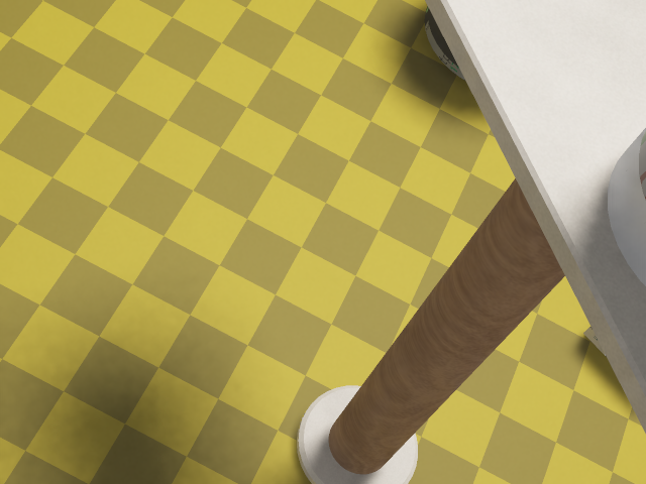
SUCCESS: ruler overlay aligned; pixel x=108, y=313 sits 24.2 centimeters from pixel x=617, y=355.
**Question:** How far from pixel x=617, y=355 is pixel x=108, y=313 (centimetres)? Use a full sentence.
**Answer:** Measured in 3D, the distance from pixel x=108, y=313 to pixel x=617, y=355 is 24.2 centimeters.

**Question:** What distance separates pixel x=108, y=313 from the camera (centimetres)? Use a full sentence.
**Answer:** Measured from the camera, pixel x=108, y=313 is 38.3 centimeters away.

